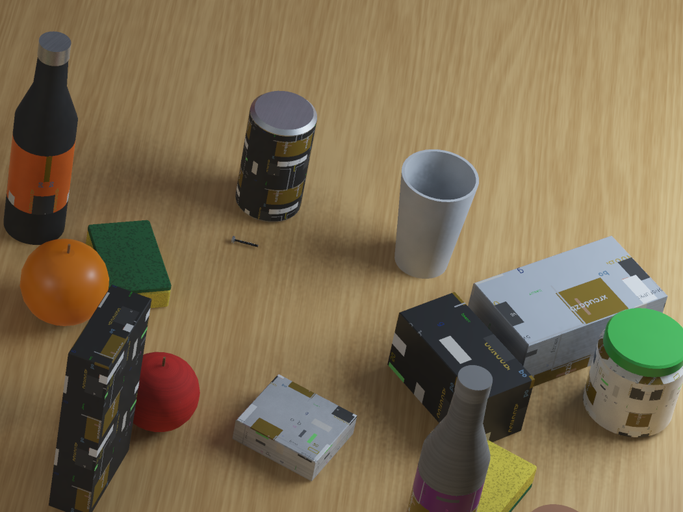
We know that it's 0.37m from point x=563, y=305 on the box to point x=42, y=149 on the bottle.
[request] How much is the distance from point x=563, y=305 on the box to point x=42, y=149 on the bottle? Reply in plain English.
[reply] From point x=563, y=305 on the box to point x=42, y=149 on the bottle it is 0.37m.
